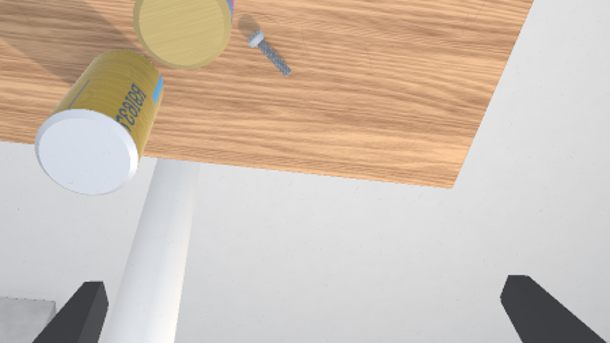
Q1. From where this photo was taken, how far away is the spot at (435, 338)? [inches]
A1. 73.6 in

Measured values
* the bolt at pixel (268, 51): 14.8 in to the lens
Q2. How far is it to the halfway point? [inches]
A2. 7.4 in

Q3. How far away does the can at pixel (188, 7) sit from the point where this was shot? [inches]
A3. 9.1 in

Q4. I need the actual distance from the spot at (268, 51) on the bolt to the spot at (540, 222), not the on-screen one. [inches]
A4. 57.7 in

